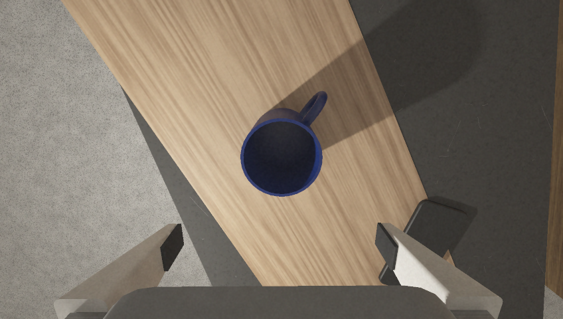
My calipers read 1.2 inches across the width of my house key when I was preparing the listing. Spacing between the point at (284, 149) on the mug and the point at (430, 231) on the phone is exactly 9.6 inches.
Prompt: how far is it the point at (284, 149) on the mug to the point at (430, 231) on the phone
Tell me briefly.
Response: 9.6 inches, as you mentioned.

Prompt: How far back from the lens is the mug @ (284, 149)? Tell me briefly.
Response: The camera is 12.8 inches from the mug @ (284, 149).

